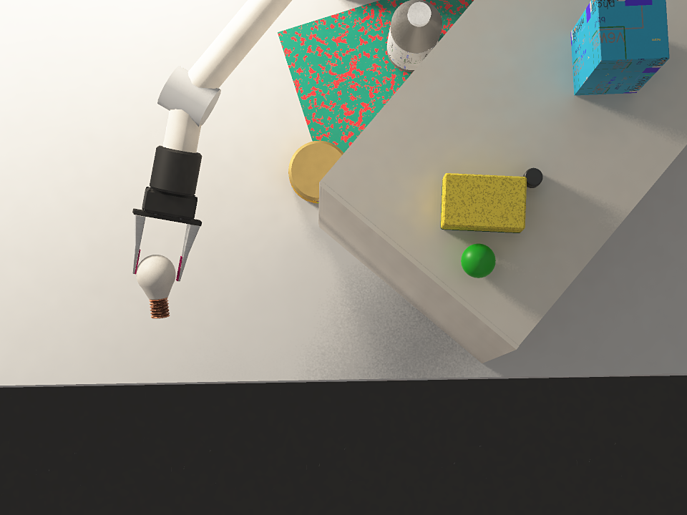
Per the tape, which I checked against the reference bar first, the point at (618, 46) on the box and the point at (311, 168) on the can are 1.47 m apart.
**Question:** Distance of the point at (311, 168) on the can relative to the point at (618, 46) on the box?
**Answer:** 1.47 m

